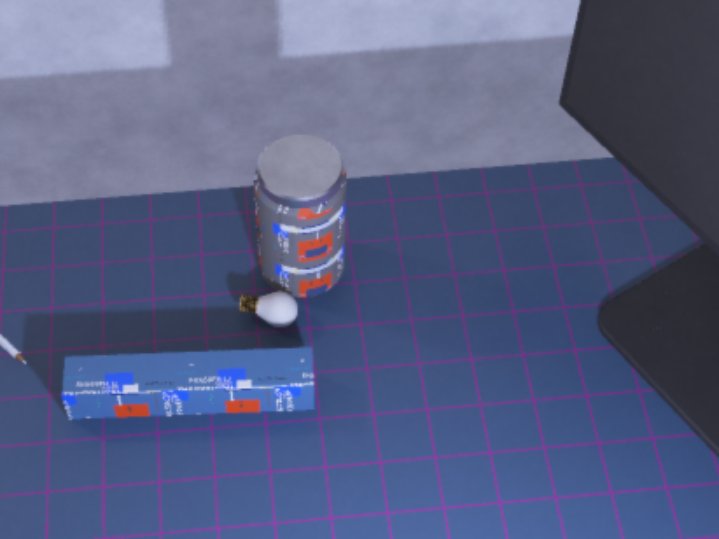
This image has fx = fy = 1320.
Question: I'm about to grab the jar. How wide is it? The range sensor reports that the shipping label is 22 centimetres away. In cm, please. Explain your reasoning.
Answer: Distance from the camera ≈ 118.2 cm
Edge pixels: (256, 216), (345, 216)
Apparent size = 345 - 256 = 89 px
True size = distance from the camera × apparent size / focal length = 118.2 × 89 / 1320 = 8.0 cm
